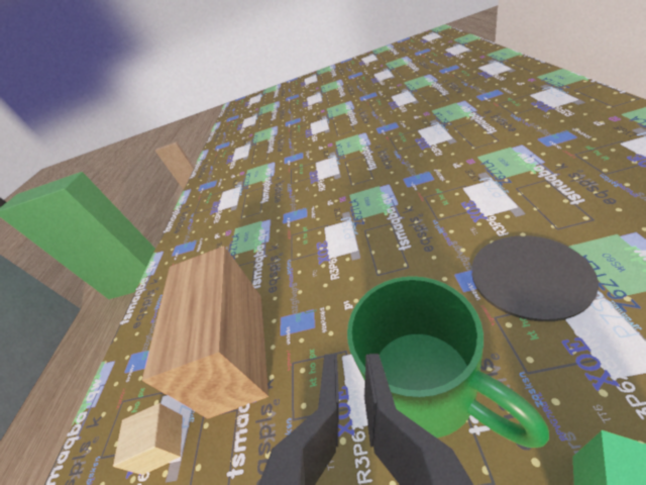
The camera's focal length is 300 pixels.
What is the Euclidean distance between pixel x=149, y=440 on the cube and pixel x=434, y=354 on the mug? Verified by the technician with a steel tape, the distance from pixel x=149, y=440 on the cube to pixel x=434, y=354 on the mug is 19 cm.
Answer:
19 cm
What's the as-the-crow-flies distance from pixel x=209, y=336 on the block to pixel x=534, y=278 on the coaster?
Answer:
about 22.5 cm
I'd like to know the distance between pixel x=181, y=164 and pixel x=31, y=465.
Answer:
about 138.8 cm
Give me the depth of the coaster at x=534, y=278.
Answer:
about 21.9 cm
